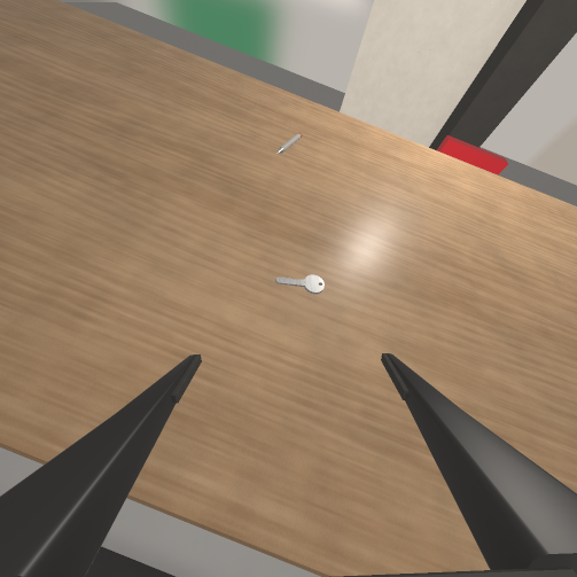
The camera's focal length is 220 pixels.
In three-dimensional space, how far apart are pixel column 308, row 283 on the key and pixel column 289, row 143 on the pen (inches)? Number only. 10.9
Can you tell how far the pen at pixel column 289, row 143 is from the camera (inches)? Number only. 14.2
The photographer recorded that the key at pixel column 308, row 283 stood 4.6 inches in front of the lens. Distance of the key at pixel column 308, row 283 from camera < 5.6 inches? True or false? True
